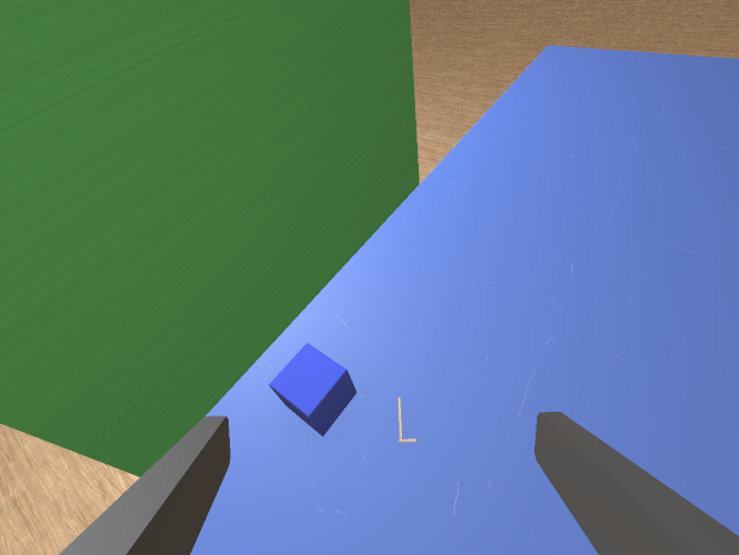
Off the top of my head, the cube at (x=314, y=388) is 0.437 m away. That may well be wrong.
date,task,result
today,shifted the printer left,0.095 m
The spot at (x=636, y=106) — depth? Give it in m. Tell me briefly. The distance from the camera to the spot at (x=636, y=106) is 0.594 m.
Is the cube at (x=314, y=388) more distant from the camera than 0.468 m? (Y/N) N
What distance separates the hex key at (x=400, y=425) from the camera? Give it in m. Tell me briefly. The hex key at (x=400, y=425) has a depth from the camera of 0.331 m.
